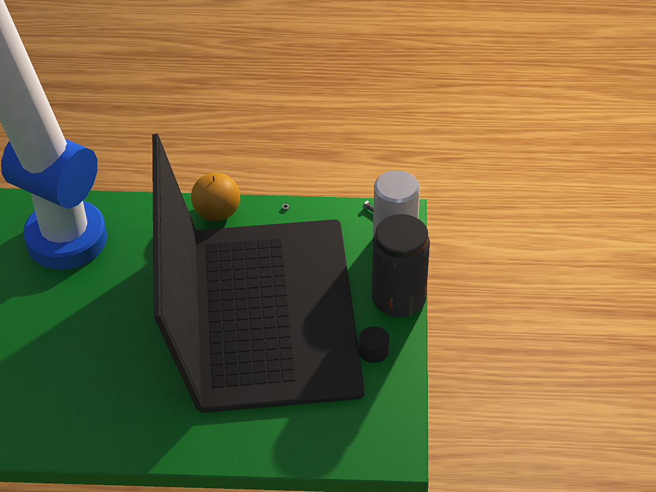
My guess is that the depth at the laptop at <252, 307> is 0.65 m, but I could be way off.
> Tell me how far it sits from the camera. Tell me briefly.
Somewhere near 1.86 m.
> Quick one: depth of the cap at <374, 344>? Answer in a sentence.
I'd say 1.79 m.
